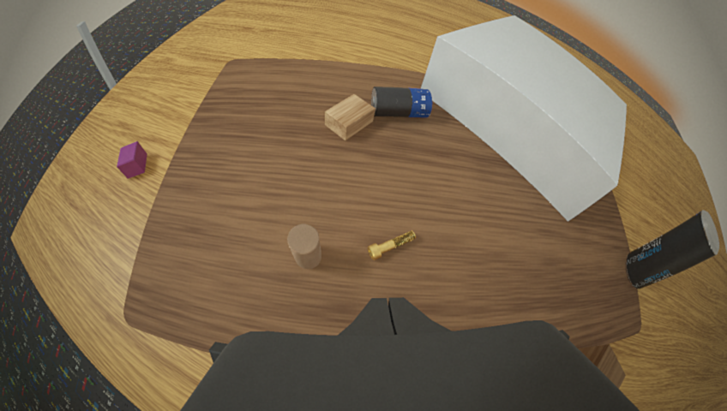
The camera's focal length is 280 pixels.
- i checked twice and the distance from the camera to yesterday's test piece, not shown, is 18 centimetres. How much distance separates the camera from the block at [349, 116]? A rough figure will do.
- ~27 centimetres
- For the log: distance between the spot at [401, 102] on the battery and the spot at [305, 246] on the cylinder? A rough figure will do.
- ~18 centimetres
